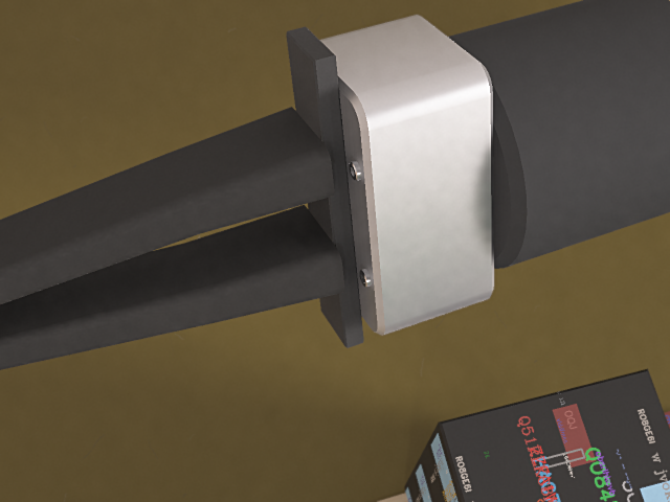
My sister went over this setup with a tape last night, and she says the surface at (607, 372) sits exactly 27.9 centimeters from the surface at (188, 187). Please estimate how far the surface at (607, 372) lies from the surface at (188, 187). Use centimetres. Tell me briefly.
Using the given value, 27.9 cm.
